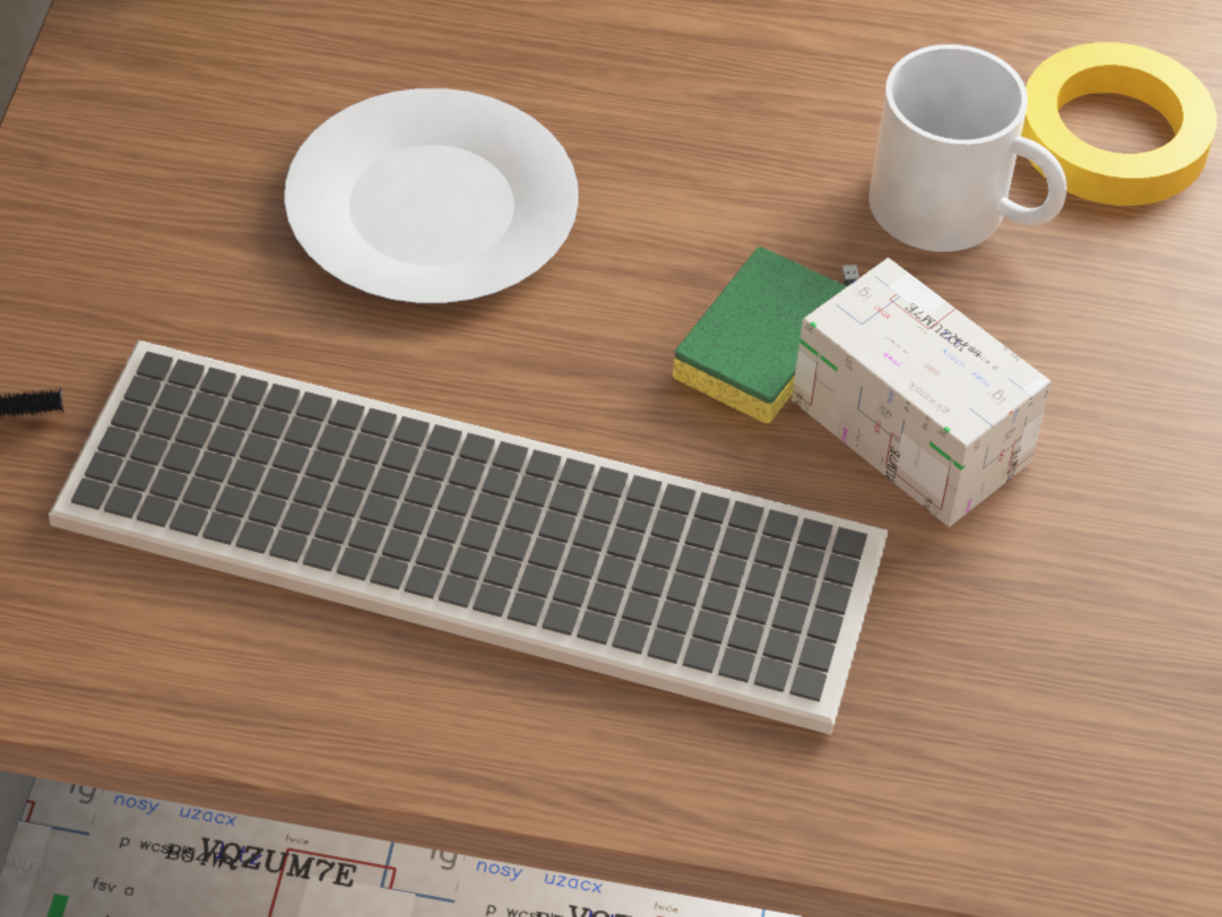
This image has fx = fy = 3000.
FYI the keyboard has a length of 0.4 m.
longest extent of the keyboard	0.4 m
